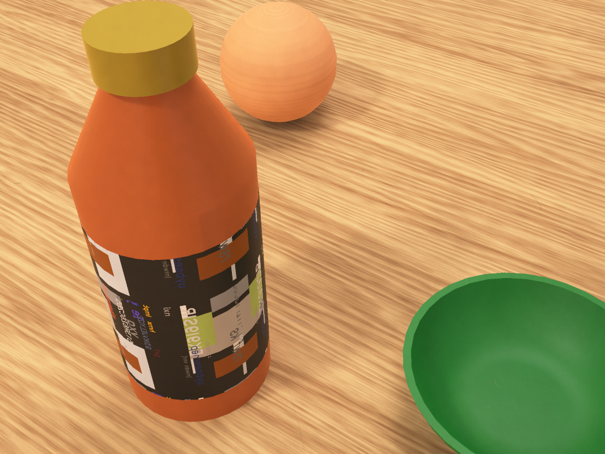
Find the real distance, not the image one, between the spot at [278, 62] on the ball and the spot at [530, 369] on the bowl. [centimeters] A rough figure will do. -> 20 cm
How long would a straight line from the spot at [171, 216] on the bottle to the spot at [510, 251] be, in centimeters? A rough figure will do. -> 19 cm
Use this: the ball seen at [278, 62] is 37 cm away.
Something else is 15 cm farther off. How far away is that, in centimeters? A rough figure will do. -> 52 cm
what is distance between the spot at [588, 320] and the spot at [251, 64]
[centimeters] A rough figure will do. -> 21 cm
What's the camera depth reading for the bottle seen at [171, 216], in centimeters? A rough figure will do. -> 20 cm
